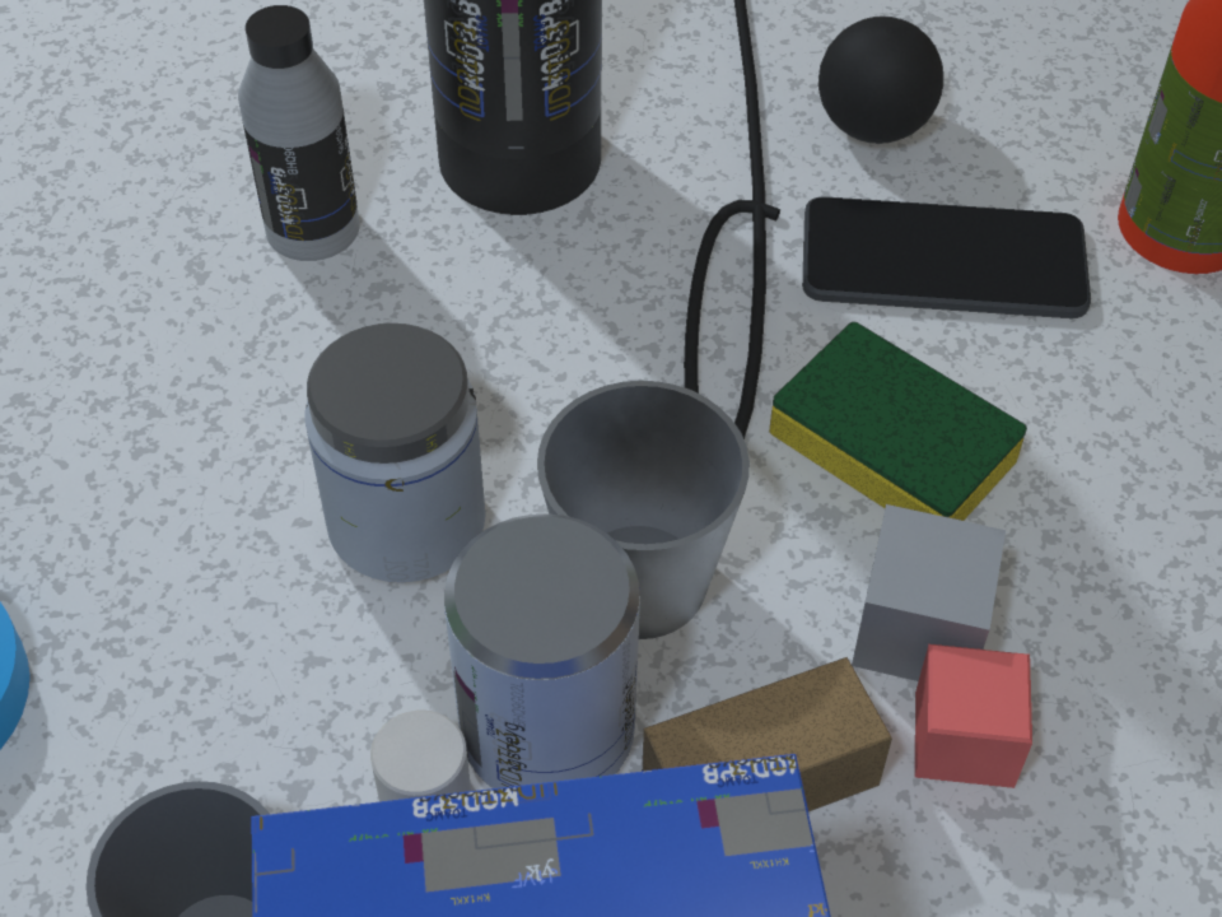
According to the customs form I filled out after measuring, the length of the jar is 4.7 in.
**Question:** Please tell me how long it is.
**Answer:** 4.7 in.

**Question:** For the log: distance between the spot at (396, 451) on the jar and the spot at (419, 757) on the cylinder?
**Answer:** It comes to 5 in.

